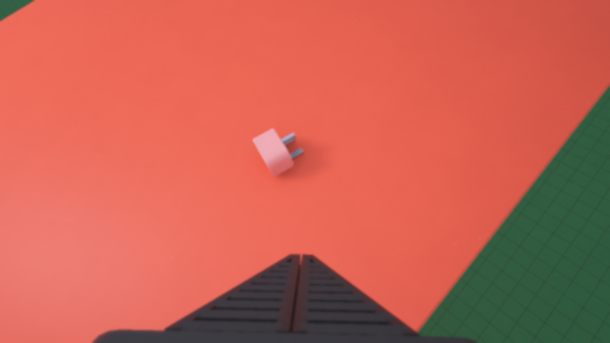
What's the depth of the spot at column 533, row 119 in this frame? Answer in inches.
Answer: 13.5 inches.
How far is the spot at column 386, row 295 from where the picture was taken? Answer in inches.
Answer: 11.2 inches.
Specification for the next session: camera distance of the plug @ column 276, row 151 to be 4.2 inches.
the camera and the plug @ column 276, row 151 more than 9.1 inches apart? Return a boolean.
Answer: True
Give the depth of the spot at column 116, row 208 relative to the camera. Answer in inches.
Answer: 15.3 inches.
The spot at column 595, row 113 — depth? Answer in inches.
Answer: 51.7 inches.
